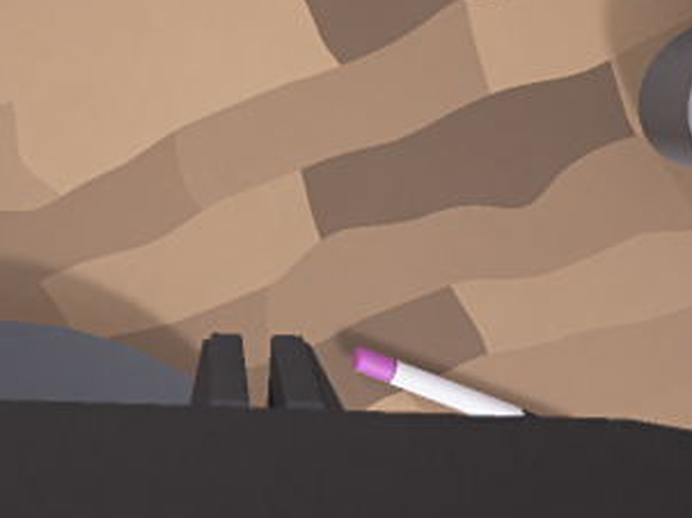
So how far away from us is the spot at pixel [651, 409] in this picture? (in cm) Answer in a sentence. It's 25.8 cm away.
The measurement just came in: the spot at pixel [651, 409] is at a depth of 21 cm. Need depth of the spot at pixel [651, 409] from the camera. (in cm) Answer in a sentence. That's given as 21 cm.
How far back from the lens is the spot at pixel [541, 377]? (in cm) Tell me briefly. Depth: 20 cm.
